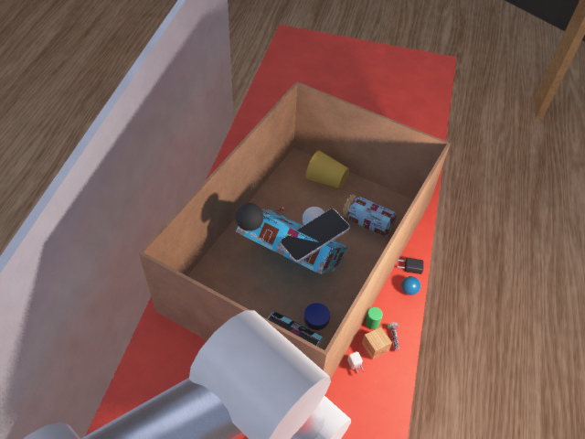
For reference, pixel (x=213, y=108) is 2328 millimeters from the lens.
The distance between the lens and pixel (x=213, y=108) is 2328 millimeters.
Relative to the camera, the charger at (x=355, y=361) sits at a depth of 1343 millimeters.
